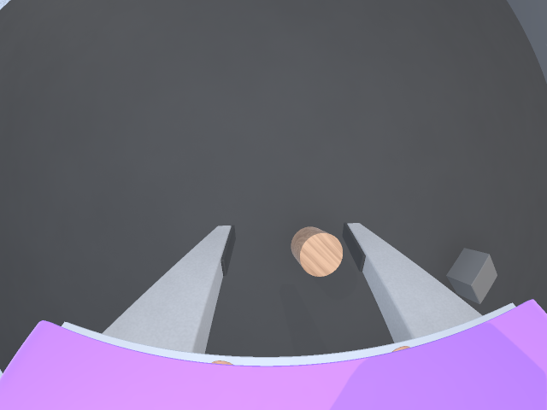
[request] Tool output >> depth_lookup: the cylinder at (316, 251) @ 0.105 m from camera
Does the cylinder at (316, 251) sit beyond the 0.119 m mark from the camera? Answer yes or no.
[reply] No.
